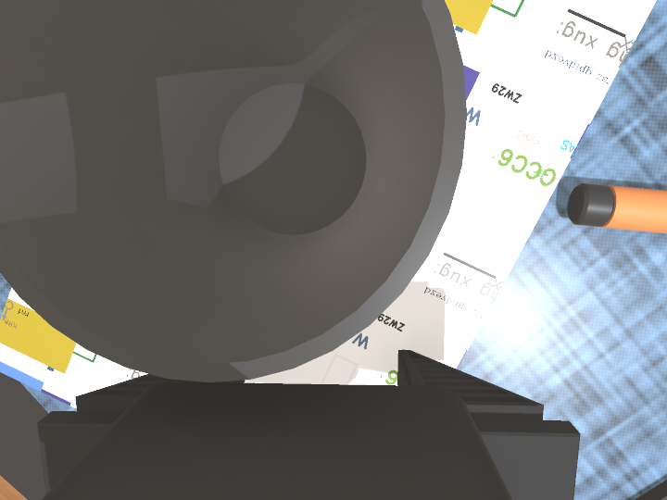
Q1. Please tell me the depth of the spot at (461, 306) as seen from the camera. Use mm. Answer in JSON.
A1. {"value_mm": 155}

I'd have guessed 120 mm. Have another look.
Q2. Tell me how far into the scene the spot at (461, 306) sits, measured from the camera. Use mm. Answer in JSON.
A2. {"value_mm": 155}

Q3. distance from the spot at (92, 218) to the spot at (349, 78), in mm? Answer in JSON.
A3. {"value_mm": 71}

